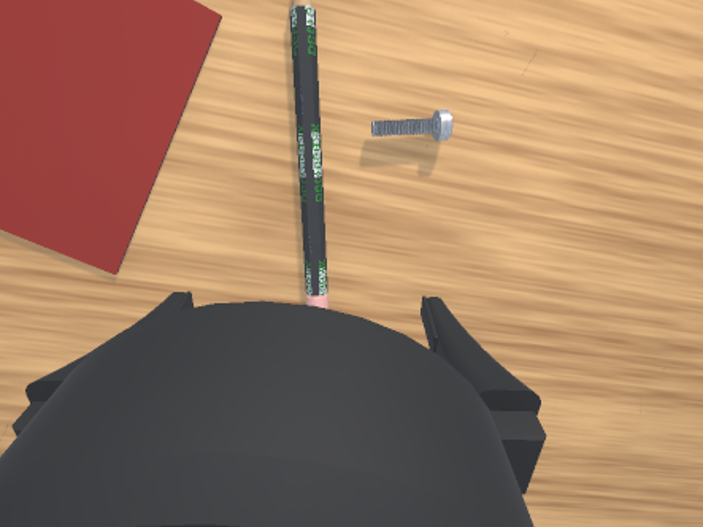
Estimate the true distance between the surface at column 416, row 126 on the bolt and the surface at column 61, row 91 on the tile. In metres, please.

approx. 0.127 metres

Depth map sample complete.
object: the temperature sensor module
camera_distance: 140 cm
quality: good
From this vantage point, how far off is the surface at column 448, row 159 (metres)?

approx. 0.164 metres

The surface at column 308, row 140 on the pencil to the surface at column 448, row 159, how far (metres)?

approx. 0.058 metres

